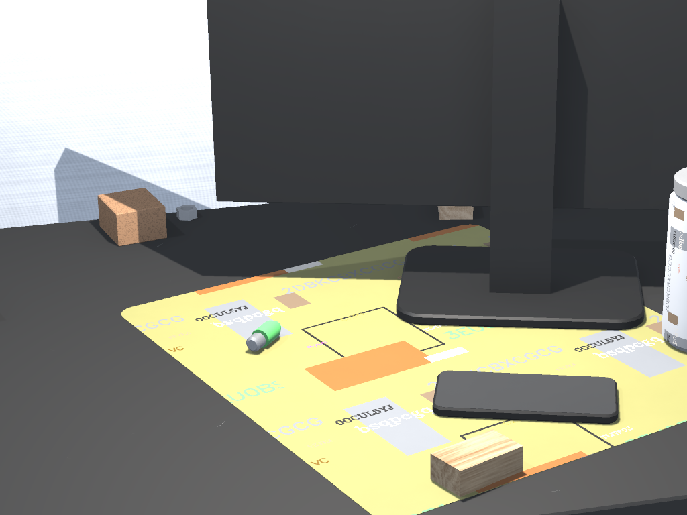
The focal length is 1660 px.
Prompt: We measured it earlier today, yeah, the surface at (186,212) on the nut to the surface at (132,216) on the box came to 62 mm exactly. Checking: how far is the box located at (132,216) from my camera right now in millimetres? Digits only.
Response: 1242

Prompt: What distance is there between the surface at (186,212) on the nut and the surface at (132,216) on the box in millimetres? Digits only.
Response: 62

